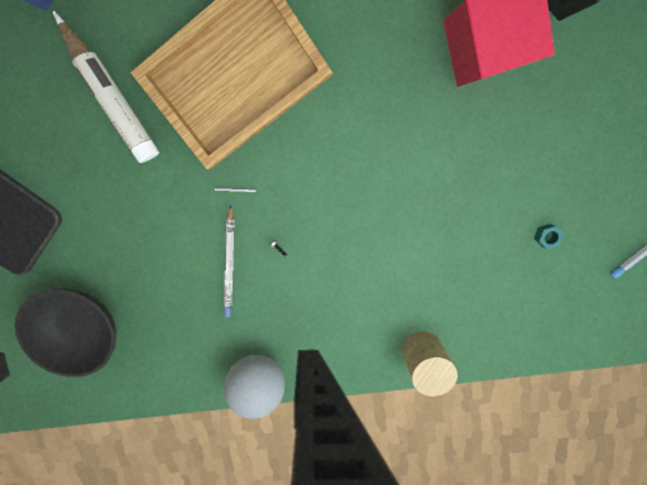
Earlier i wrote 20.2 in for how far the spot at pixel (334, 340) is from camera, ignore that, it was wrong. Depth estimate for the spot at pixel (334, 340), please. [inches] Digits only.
15
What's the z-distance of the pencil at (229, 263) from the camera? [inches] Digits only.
13.8
